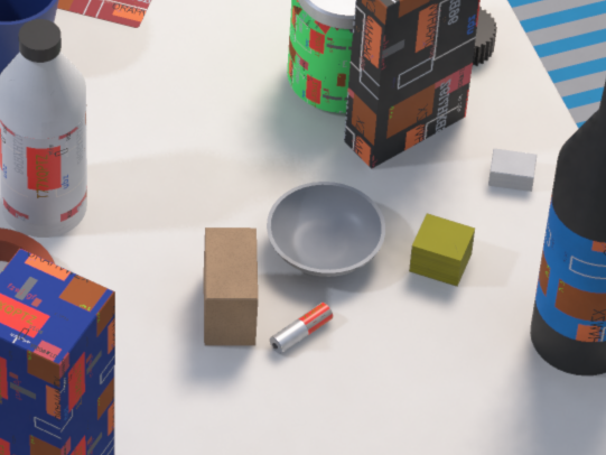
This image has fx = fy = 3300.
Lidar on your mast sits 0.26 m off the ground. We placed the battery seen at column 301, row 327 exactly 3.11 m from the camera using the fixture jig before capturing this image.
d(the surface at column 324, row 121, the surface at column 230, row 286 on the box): 0.3 m
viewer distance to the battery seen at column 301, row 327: 3.11 m
